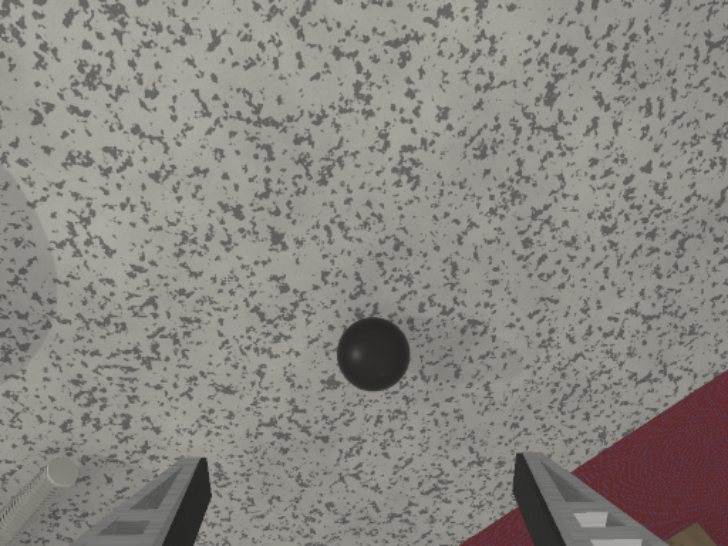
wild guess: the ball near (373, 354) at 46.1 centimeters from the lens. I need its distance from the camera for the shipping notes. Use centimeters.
21.1 centimeters
